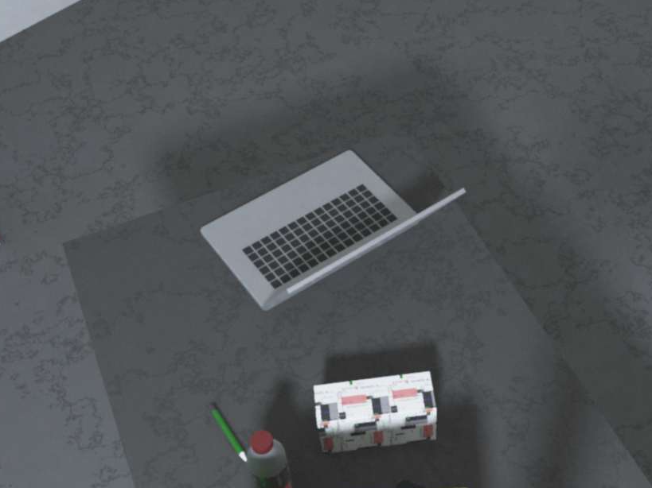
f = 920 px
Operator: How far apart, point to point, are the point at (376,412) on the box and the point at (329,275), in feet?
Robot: About 1.2 feet
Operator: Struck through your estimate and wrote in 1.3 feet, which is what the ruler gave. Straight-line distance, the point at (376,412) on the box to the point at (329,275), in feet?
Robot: 1.3 feet
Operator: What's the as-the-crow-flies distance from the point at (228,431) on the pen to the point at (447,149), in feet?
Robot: About 6 feet
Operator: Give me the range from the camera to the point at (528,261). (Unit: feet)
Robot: About 9.3 feet
